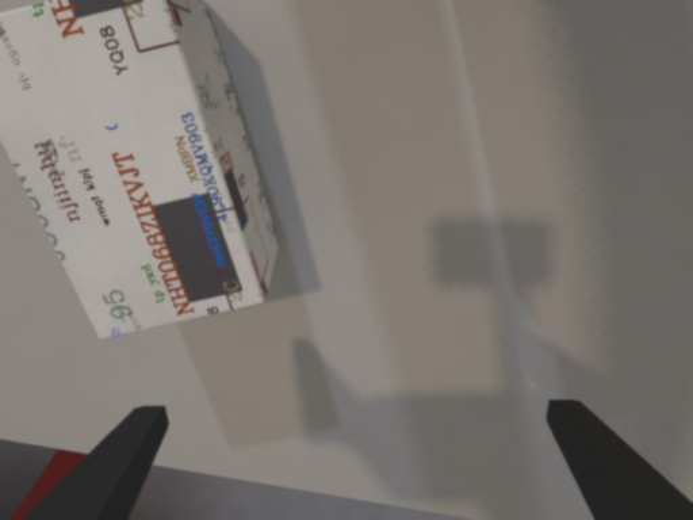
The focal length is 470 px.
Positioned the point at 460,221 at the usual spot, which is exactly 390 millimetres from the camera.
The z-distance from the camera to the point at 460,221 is 390 millimetres.
